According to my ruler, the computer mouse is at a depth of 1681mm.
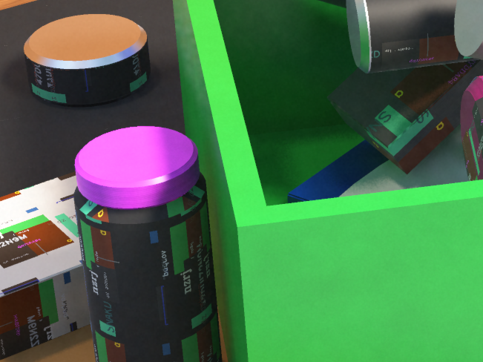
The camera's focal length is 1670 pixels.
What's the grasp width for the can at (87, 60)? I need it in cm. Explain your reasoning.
Depth ≈ 113.9 cm
Endpoints: (27, 69), (148, 51)
Apparent size = √((148 - 27)² + (69 - 51)²) = 122 px
Actual size = depth · apparent size / focal length = 113.9 · 122 / 1670 = 8.3 cm
